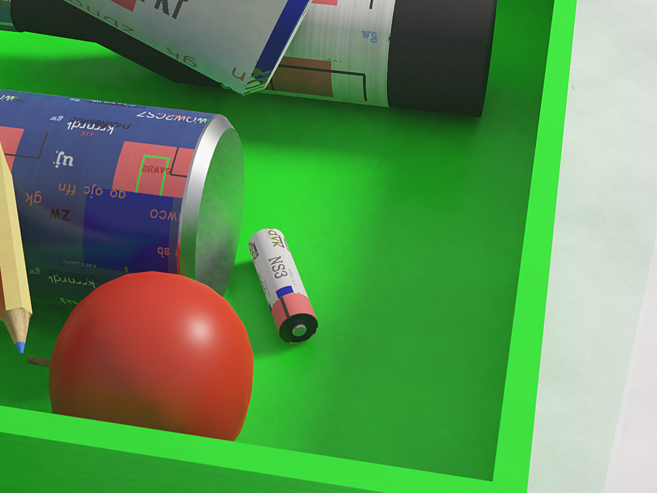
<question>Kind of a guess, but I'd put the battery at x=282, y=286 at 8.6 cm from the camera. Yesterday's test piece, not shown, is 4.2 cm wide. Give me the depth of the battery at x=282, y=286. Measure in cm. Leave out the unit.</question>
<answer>46.1</answer>
